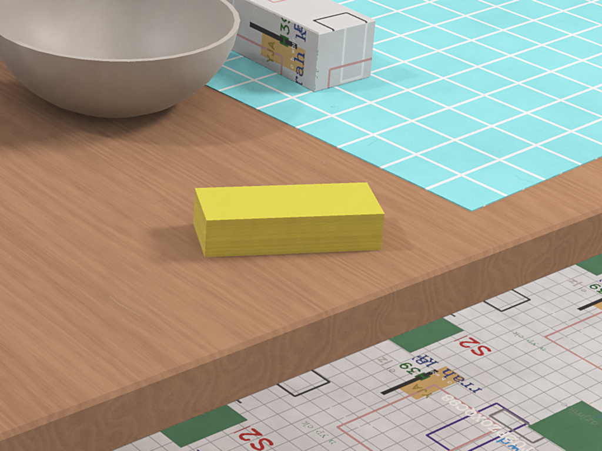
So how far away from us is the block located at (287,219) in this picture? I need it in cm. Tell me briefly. 78.7 centimetres or so.
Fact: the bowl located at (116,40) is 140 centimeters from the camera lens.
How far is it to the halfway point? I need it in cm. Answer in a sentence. That comes to 70 centimetres.
